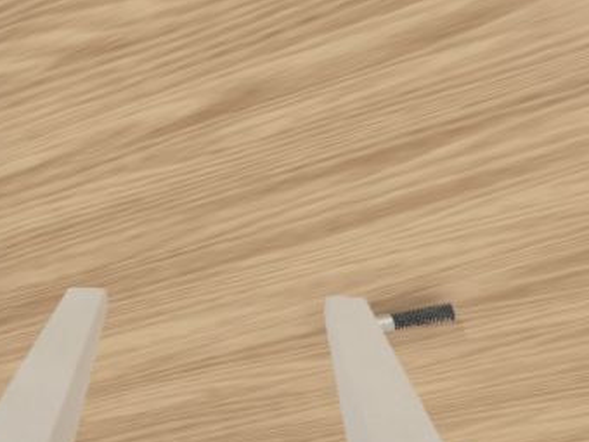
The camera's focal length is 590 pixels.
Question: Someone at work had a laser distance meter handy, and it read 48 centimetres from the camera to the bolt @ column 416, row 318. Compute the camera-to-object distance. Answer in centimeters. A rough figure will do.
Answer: 48 centimetres

